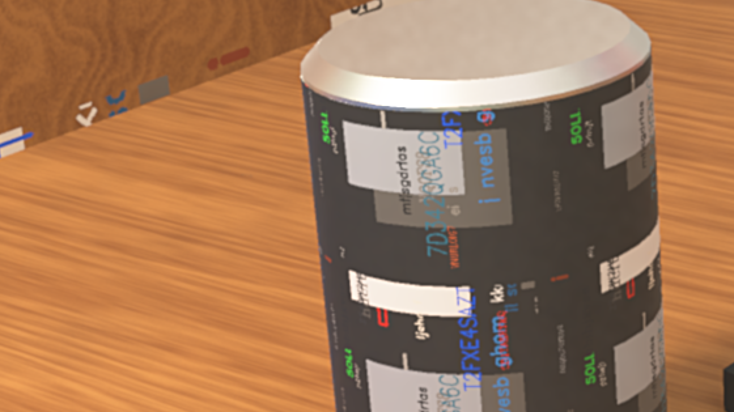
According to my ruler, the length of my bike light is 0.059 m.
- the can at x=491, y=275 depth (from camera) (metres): 0.466
